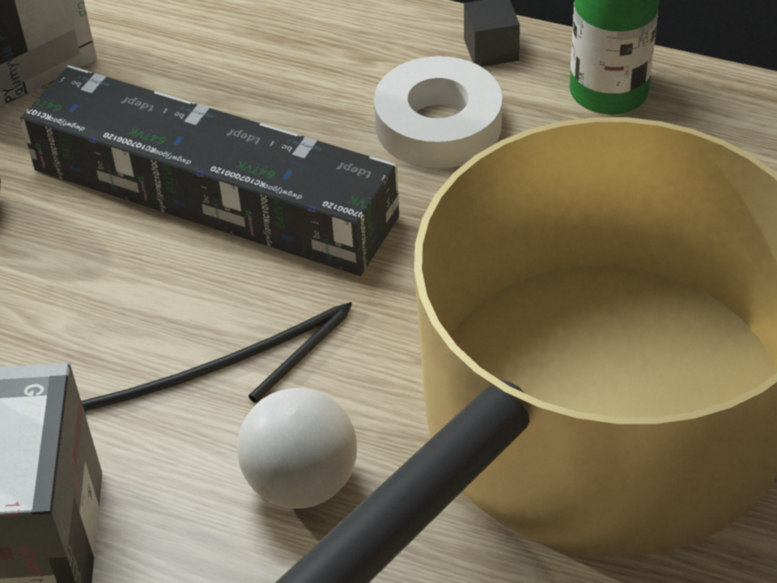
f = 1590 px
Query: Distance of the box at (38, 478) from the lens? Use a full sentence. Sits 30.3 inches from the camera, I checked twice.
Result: Along the camera's viewing axis, the box at (38, 478) is 30.3 inches out.
